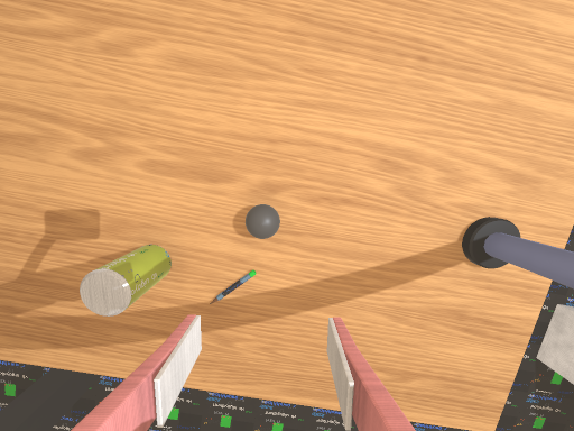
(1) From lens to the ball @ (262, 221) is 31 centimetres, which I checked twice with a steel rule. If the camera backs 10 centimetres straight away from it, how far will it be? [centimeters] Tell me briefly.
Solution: Going by the figure you gave, it's 41 centimetres.
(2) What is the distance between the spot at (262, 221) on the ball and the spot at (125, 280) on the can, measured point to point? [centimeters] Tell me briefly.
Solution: It comes to 16.8 centimetres.
